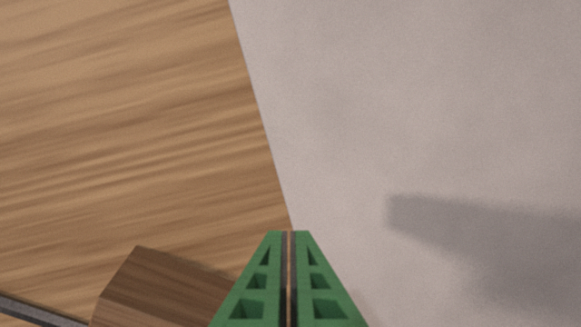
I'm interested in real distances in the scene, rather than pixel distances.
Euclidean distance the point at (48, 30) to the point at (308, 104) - 9.4 cm
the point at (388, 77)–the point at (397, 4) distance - 2.4 cm
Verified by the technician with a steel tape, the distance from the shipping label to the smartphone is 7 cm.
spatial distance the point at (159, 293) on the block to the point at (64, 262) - 5.4 cm
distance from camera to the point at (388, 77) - 12.9 cm
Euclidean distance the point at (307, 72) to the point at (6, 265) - 15.4 cm
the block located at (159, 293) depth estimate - 13.4 cm
